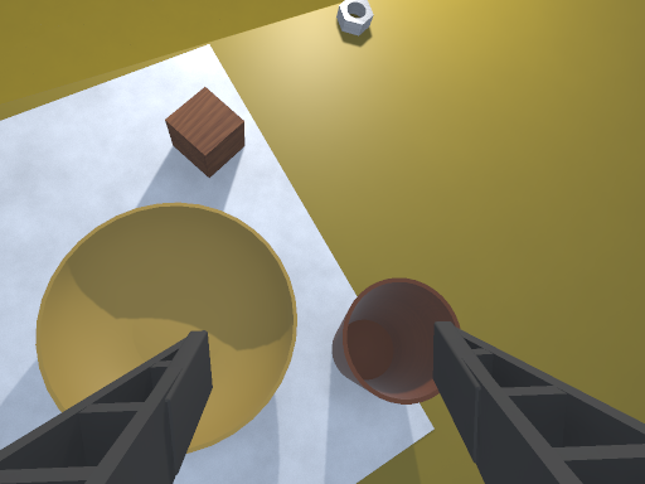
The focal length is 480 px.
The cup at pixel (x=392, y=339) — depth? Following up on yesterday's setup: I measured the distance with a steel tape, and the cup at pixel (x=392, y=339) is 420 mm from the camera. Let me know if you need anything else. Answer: 420 mm
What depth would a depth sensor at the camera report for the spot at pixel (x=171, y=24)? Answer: About 1390 mm
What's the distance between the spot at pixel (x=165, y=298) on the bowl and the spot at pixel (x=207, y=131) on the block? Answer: About 144 mm
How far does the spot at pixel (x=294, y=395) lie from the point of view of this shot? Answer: About 400 mm
